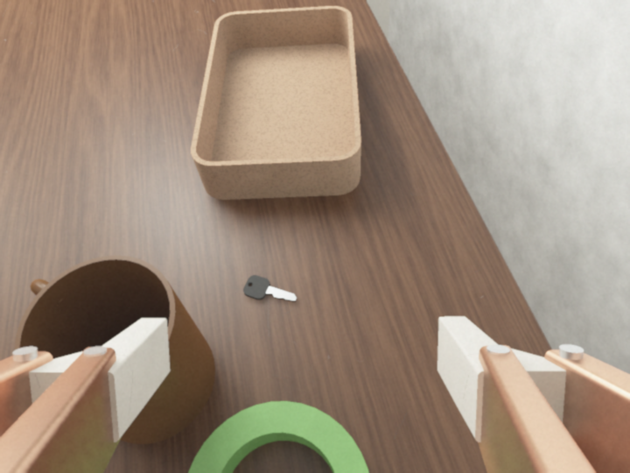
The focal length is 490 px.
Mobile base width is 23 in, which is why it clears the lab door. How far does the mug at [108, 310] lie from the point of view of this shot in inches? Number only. 14
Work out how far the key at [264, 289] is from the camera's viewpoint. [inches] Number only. 16
